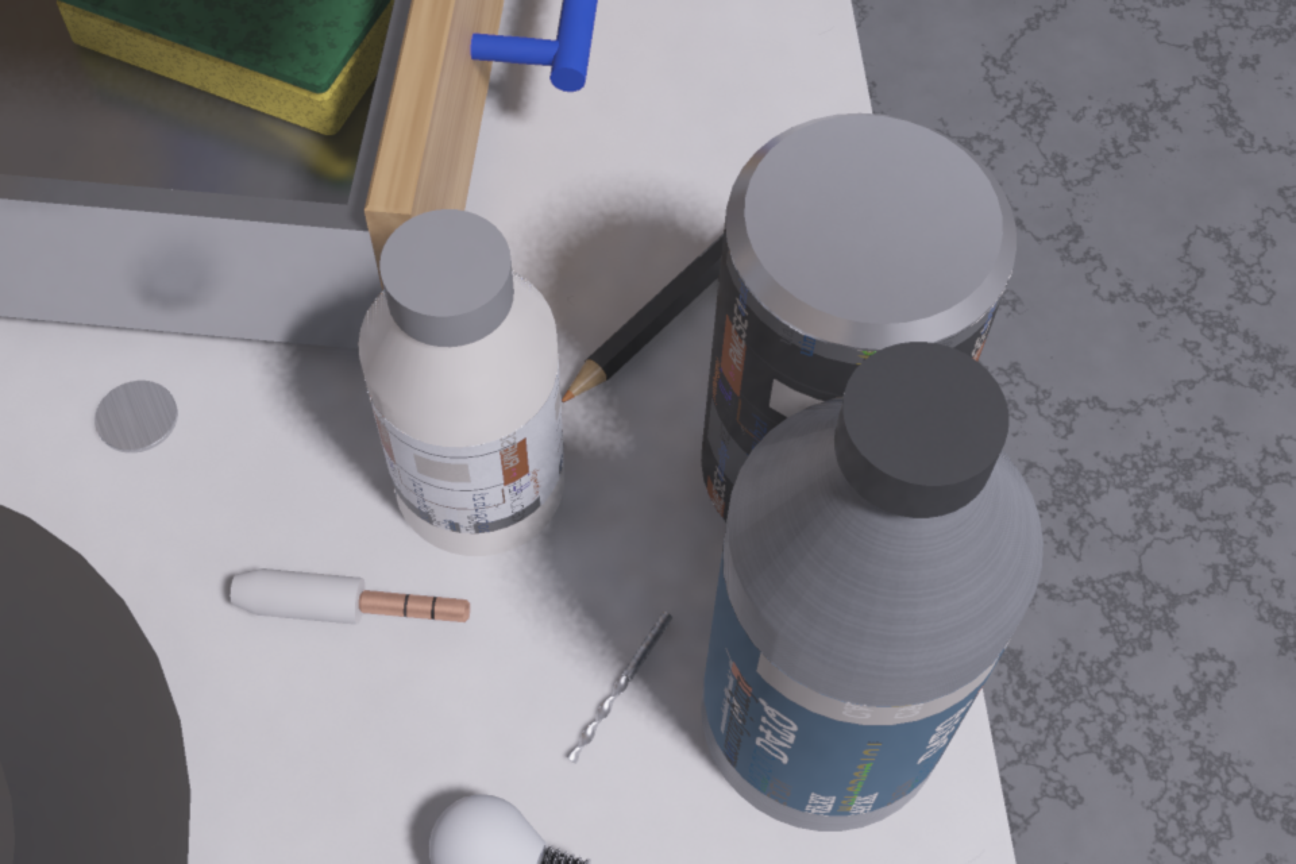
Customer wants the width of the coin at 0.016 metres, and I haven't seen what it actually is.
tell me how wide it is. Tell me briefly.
0.024 metres or so.
